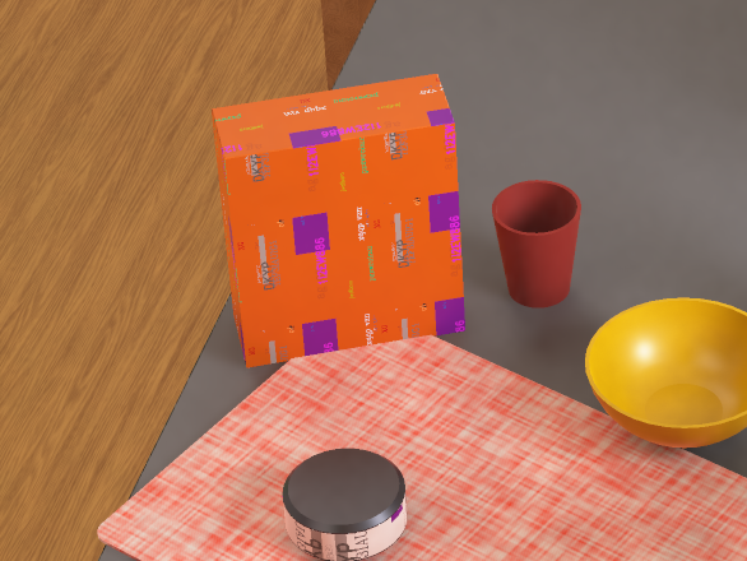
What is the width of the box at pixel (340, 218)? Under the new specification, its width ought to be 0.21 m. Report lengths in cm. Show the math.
Depth ~ 230.0 cm
Edge pixels: (225, 238), (458, 202)
Size in pixels = sqrt((458 - 225)**2 + (238 - 202)**2) = 236 px
Focal length ~ 3200 px
True size = depth * size in pixels / focal length = 230.0 * 236 / 3200 = 17.0 cm
